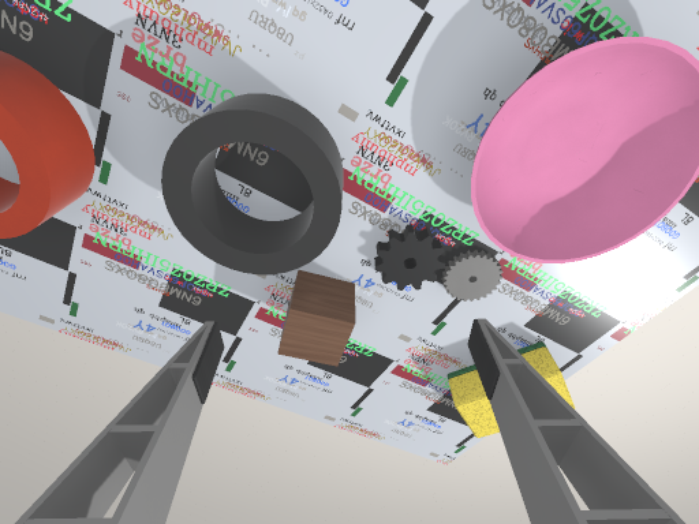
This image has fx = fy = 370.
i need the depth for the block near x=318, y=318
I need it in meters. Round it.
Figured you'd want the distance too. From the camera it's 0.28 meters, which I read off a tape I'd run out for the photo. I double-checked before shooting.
0.28 meters
